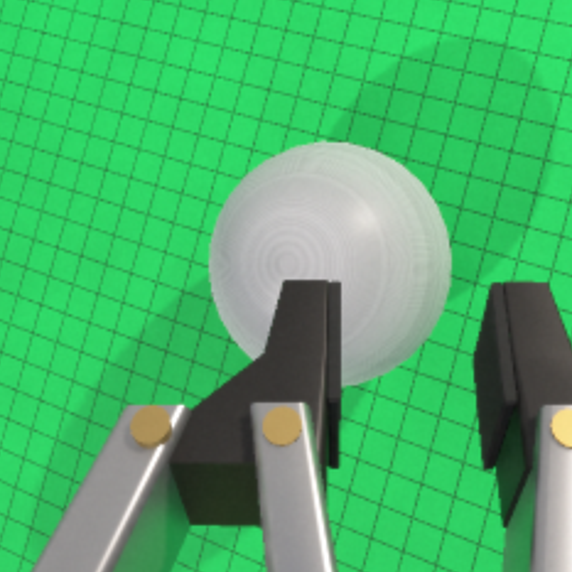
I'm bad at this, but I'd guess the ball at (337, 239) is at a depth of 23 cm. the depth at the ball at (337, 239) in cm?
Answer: In camera coordinates, the ball at (337, 239) has a depth of 19.2 cm.
